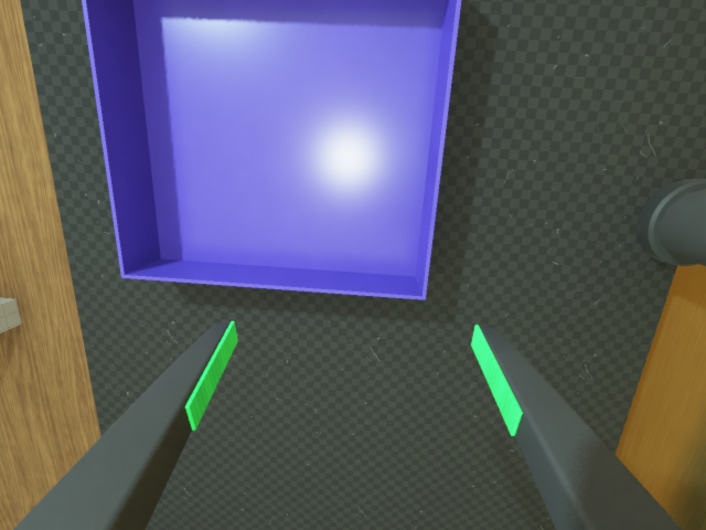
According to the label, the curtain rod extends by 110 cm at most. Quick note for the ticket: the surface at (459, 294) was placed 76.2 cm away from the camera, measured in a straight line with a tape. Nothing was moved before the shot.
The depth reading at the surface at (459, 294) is 76.2 cm.
